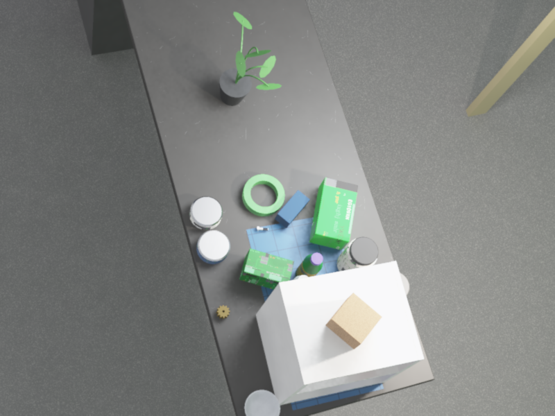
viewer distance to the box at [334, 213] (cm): 258
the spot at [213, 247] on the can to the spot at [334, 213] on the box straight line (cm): 33
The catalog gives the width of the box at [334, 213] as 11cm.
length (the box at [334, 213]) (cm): 19
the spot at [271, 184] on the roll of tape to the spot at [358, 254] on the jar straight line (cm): 35
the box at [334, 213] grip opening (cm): 11
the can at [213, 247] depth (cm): 275
